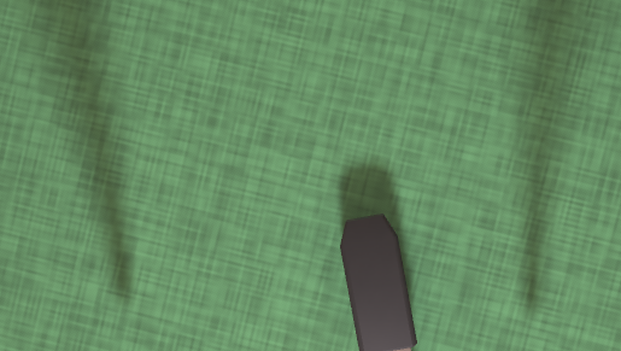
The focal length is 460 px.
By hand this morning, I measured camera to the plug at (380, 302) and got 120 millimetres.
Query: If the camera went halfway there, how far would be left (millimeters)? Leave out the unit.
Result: 60
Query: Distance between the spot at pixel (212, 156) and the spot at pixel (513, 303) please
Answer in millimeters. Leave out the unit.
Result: 97
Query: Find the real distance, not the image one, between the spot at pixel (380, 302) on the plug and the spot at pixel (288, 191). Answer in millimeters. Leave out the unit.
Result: 41
